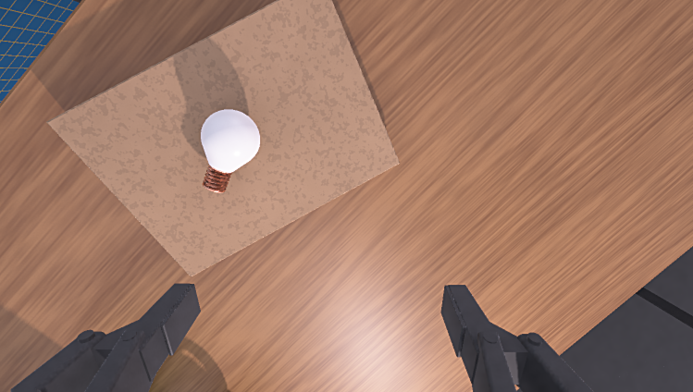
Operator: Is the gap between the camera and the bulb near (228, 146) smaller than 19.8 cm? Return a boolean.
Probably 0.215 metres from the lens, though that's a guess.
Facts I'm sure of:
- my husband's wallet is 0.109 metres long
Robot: True.
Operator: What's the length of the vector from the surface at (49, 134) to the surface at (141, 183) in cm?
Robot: ~6.3 cm.
